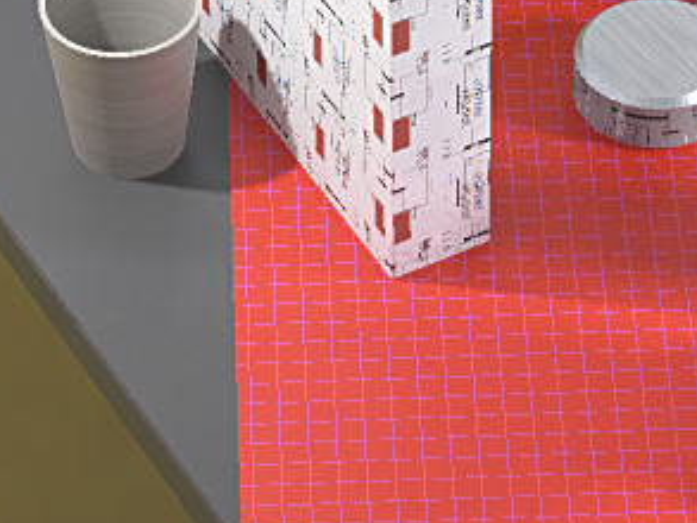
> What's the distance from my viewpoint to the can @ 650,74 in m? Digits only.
2.56
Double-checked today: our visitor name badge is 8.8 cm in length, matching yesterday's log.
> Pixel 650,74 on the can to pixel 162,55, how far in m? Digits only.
0.25
